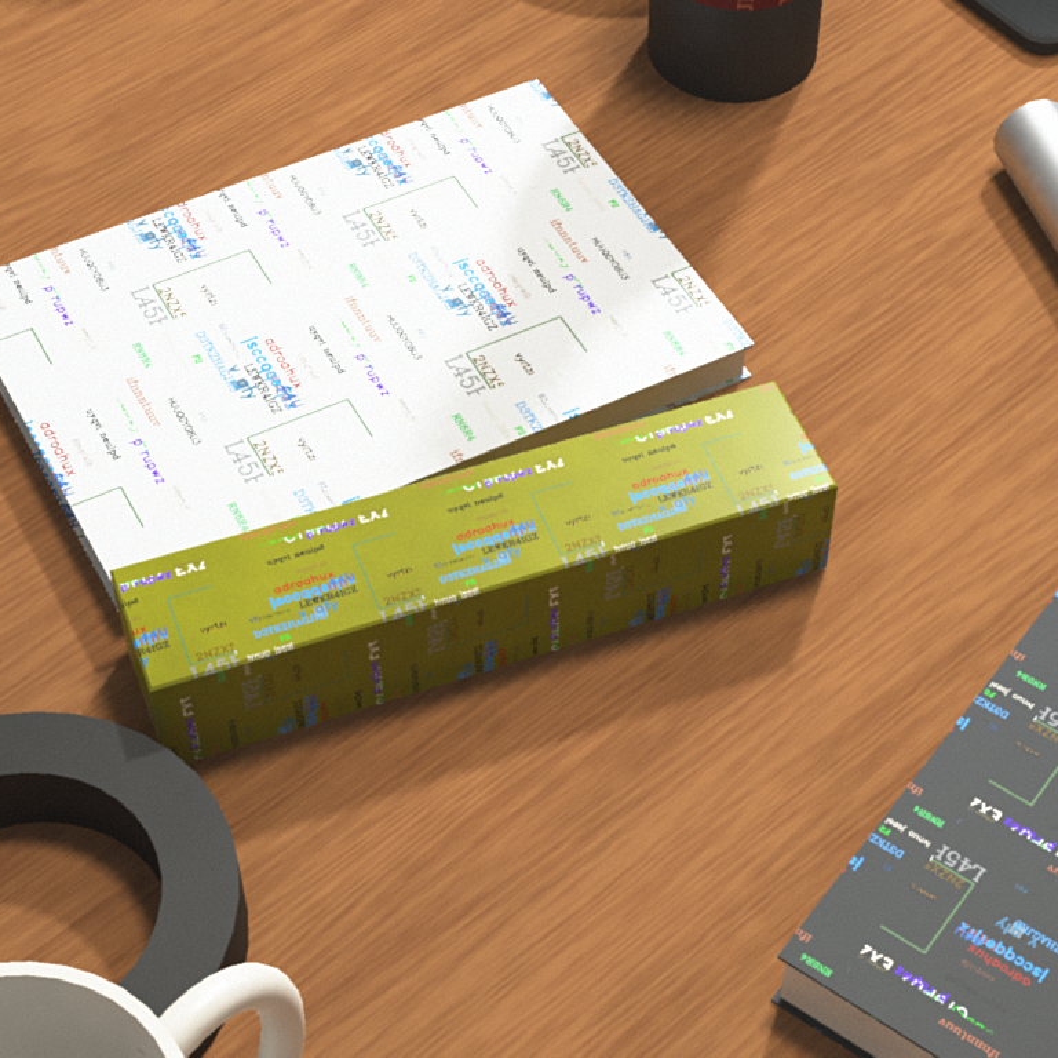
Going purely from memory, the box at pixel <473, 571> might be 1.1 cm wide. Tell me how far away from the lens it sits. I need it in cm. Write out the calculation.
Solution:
Actual size ≈ 5.6 cm
Edge pixels: (454, 471), (509, 663)
Apparent size = √((509 - 454)² + (663 - 471)²) = 200 px
Focal length ≈ 2380 px
Depth = focal length · actual size / apparent size = 2380 · 5.6 / 200 = 66.6 cm
